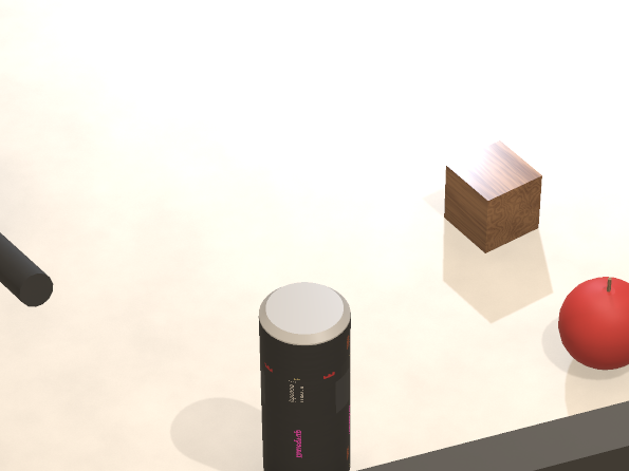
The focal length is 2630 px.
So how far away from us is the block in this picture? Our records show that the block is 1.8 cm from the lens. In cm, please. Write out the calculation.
1.8 cm can't be right, so I'll go by the picture.
Real size: about 7.3 cm
Endpoints: (446, 218), (539, 173)
Size in pixels = sqrt((539 - 446)^2 + (218 - 173)^2) = 103 px
Depth = focal length * real size / size in pixels = 2630 * 7.3 / 103 = 186.4 cm
